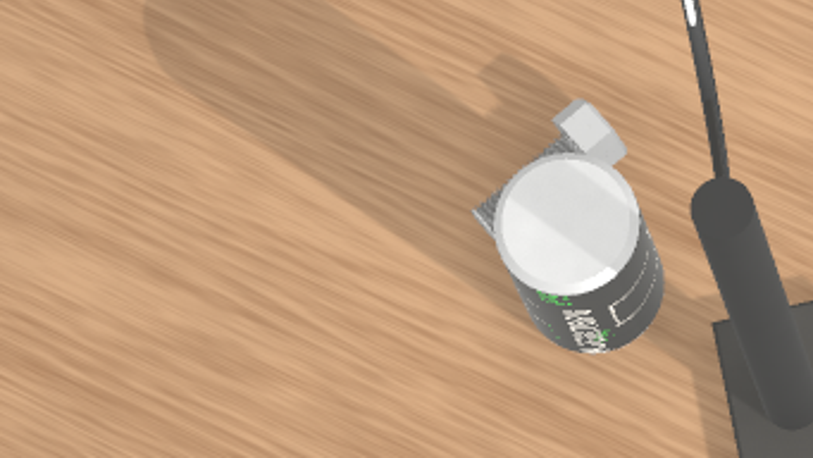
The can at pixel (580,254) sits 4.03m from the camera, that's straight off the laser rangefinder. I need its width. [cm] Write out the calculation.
Distance ≈ 403.0 cm (given)
Edges: (515, 285), (645, 220)
Span in the image = sqrt((645 - 515)^2 + (285 - 220)^2) = 145 px
Focal length ≈ 7550 px
Physical span = distance * span in the image / focal length = 403.0 * 145 / 7550 = 7.7 cm
